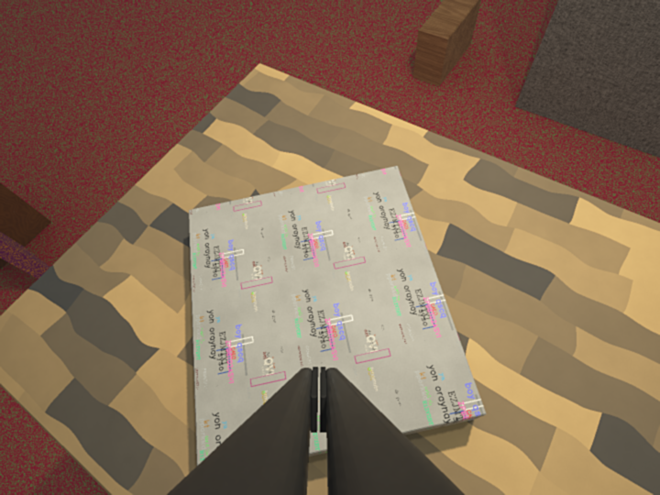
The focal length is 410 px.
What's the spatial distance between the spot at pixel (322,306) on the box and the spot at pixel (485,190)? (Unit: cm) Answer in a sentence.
Measured point to point, the spot at pixel (322,306) on the box and the spot at pixel (485,190) are 24.1 cm apart.
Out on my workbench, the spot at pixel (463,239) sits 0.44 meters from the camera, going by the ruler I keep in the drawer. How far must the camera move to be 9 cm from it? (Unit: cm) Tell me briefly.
It works out to 35 cm.
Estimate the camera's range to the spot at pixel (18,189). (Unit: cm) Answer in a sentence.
The camera sees the spot at pixel (18,189) at a depth of 169 cm.
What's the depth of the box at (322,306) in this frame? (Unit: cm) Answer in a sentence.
Measured from the camera, the box at (322,306) is 37.2 cm away.
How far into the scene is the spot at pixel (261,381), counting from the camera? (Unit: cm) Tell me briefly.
The depth of the spot at pixel (261,381) is 34.5 cm.
